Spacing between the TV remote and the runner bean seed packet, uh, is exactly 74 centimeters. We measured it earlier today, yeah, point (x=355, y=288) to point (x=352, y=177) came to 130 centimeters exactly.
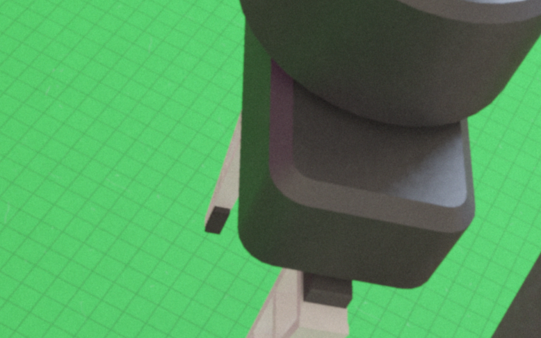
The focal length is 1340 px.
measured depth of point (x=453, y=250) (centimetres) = 166.1
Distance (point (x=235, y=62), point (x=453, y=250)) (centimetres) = 39.2
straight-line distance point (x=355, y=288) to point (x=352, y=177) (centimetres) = 130
